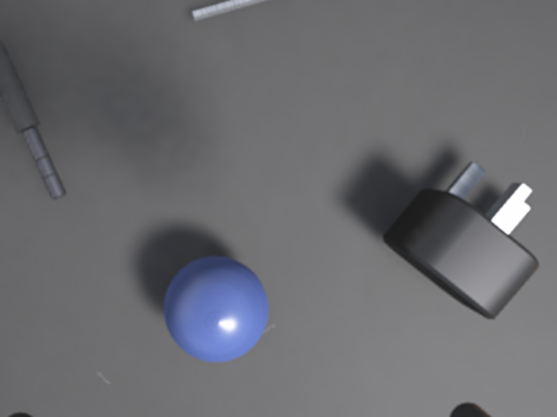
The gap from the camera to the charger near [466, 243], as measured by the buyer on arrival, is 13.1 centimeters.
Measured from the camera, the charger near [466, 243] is 13.1 centimeters away.
